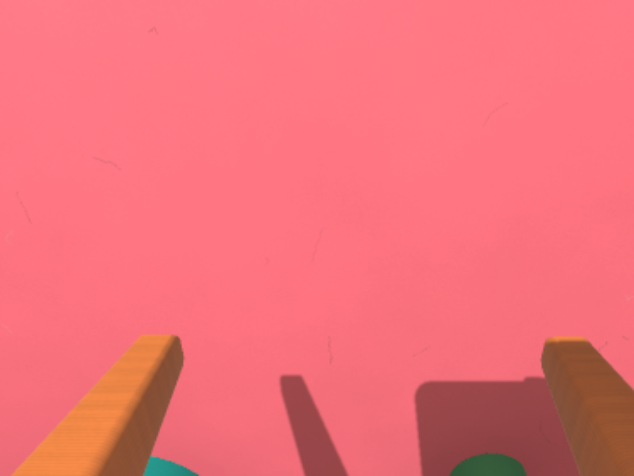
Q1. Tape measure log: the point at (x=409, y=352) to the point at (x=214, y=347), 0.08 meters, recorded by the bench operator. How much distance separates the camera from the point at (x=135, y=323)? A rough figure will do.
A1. About 0.22 meters

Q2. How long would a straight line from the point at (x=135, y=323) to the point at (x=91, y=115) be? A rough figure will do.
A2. About 0.08 meters

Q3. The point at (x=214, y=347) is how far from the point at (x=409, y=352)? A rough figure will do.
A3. 0.08 meters

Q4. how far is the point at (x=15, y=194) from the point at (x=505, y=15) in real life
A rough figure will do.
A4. About 0.17 meters

